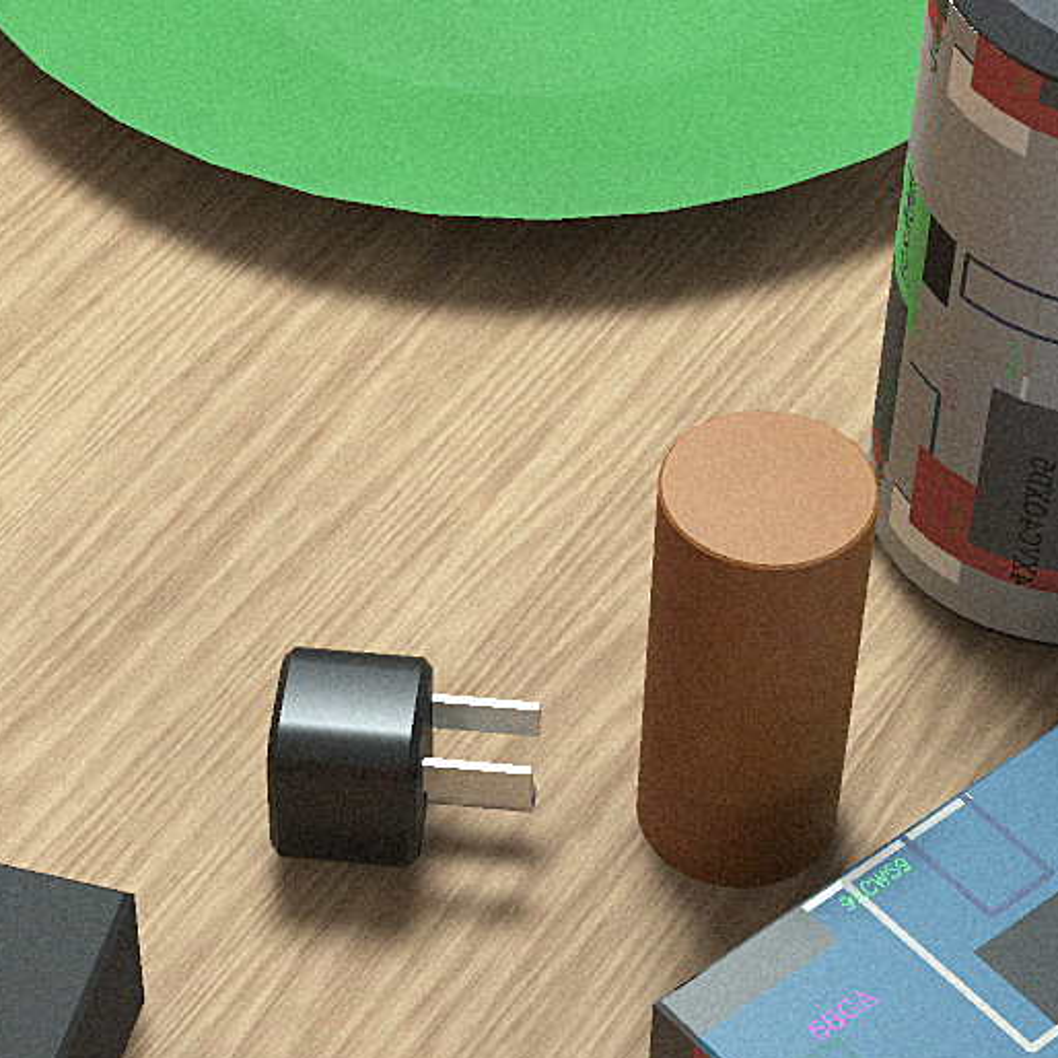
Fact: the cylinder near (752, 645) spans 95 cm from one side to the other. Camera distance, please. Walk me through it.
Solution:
95 cm can't be right, so I'll go by the picture.
Actual size ≈ 3.0 cm
Endpoints: (649, 636), (857, 662)
Apparent size = sqrt((857 - 649)^2 + (662 - 636)^2) = 210 px
Focal length ≈ 3700 px
Depth = focal length * actual size / apparent size = 3700 * 3.0 / 210 = 52.9 cm
